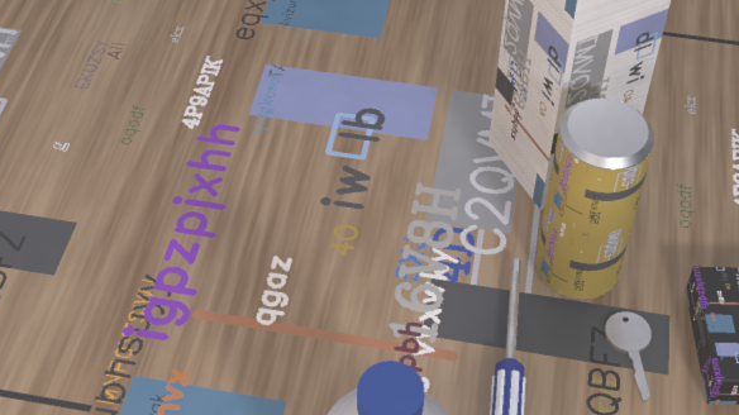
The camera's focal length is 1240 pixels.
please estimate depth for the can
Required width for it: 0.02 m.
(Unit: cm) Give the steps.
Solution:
Actual size ≈ 5.2 cm
Opposite edges: (548, 187), (636, 210)
Apparent size = √((636 - 548)² + (210 - 187)²) = 91 px
Distance from the camera = focal length · actual size / apparent size = 1240 · 5.2 / 91 = 70.9 cm
